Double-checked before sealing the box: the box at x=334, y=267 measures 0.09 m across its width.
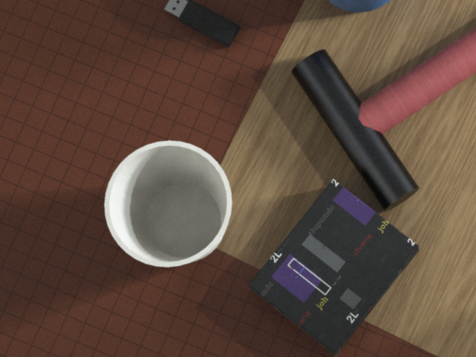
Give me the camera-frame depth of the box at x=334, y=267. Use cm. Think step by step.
Real span ~ 9.0 cm (as stated)
Edge pixels: (291, 232), (378, 301)
Apparent span = sqrt((378 - 291)**2 + (301 - 232)**2) = 111 px
Focal length ~ 1970 px
Depth = focal length * real span / apparent span = 1970 * 9.0 / 111 = 159.7 cm
